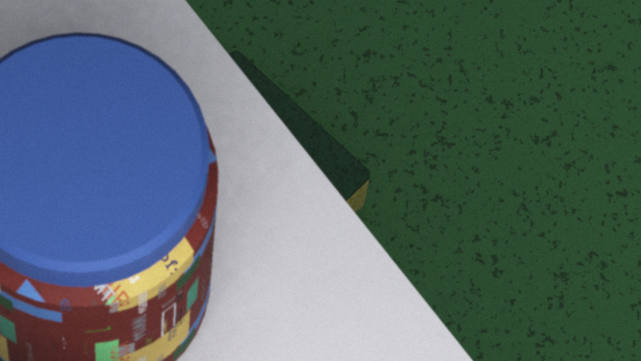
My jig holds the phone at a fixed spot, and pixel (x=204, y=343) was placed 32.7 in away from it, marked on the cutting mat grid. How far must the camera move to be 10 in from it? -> 22.7 in.
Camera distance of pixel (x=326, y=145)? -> About 50.7 in.
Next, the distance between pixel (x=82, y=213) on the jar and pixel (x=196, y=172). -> About 1.2 in.
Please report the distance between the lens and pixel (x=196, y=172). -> About 29 in.
